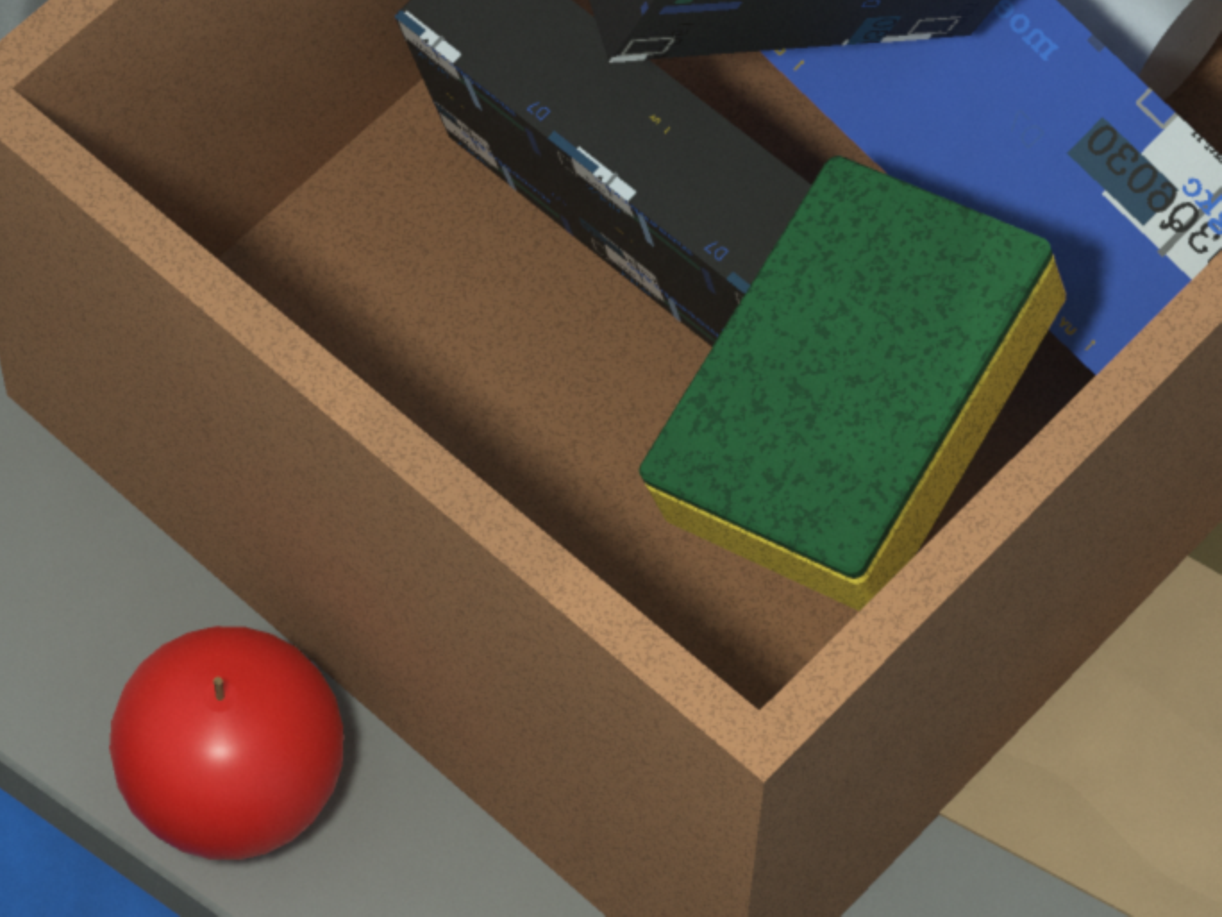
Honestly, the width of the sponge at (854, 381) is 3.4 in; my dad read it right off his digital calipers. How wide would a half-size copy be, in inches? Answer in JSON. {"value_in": 1.7}
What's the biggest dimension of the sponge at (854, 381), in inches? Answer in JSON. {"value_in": 5.1}
